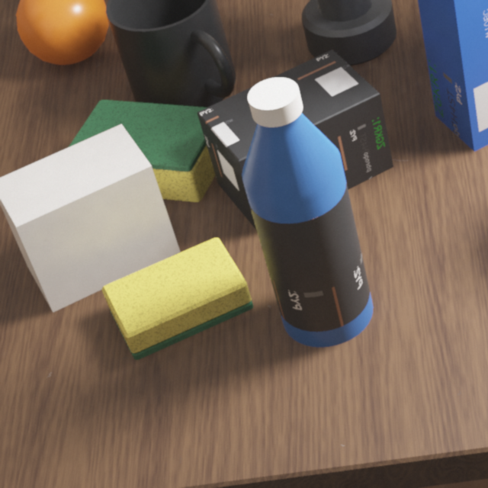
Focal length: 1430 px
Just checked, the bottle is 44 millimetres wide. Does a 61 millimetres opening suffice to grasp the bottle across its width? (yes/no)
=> Yes
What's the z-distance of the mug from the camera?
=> The depth is 810 millimetres.
